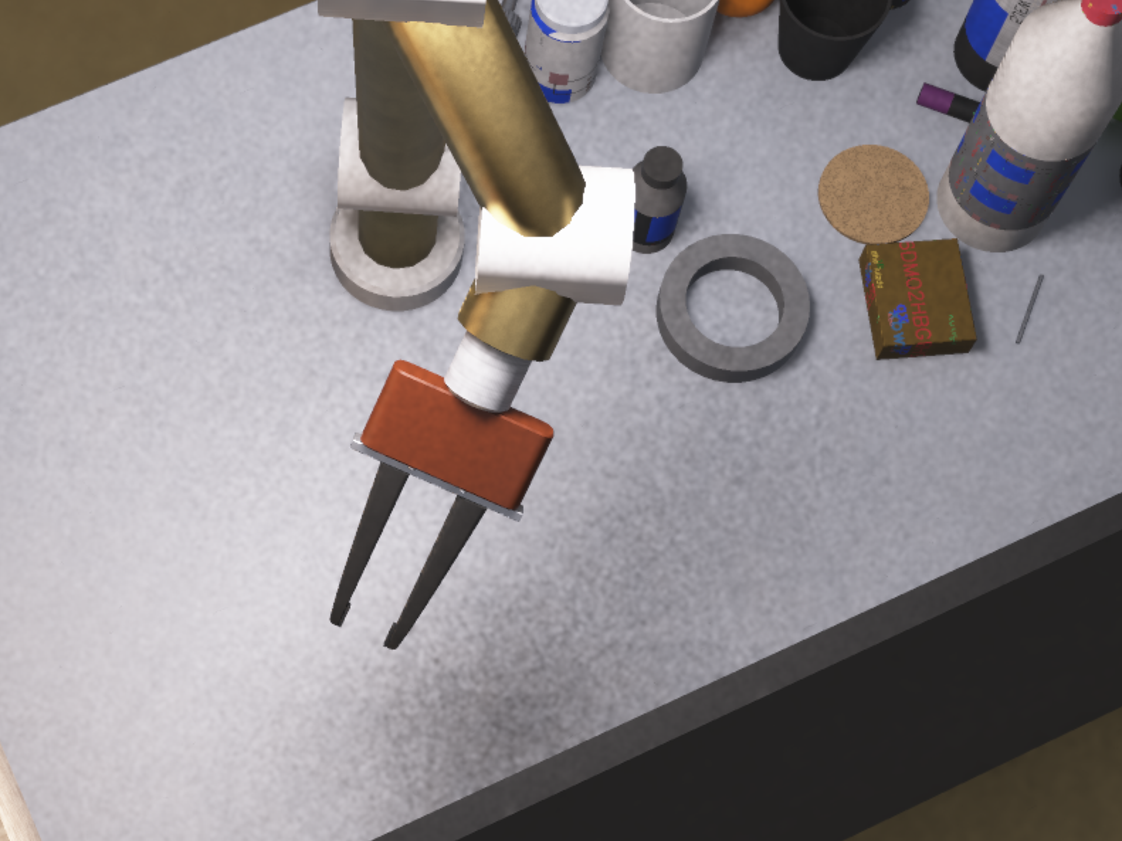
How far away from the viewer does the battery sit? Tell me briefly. The battery sits about 1.9 m away.
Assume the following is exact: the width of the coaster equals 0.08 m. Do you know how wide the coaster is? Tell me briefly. 0.08 m wide.
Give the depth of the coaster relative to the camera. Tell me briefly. That's 1.74 m.
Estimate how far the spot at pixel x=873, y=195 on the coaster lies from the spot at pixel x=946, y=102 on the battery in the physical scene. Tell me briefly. I get 0.09 m.
